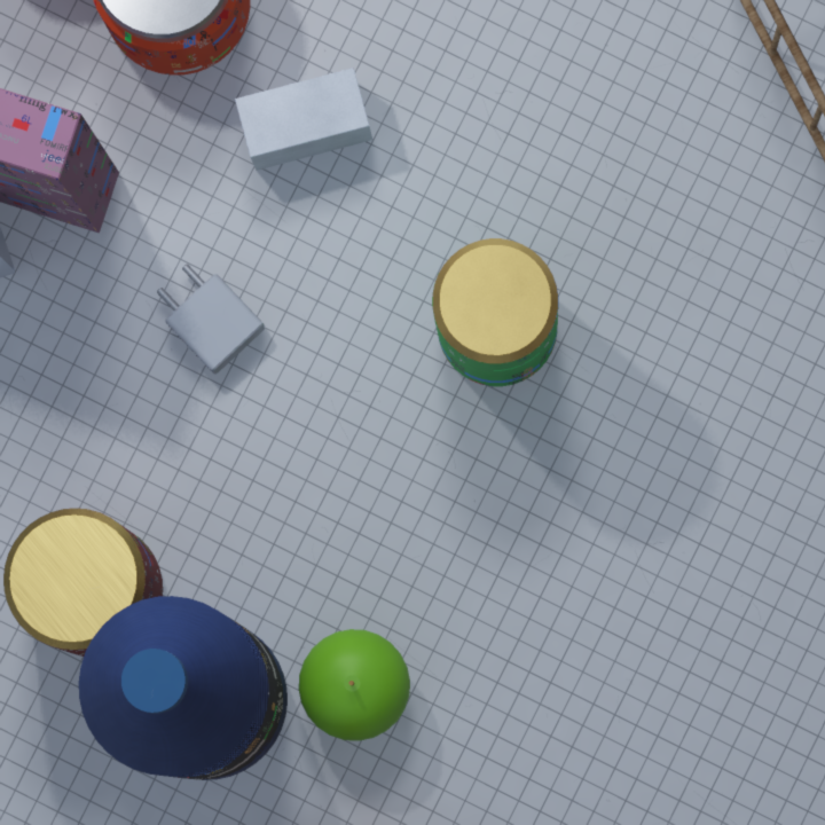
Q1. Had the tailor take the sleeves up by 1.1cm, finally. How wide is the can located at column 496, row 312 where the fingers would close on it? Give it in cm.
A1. Probably around 6cm.

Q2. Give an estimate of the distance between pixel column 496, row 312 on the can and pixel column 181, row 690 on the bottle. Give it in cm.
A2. Around 31cm, point to point.

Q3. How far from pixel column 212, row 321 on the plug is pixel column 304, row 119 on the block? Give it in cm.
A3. I get 12cm.

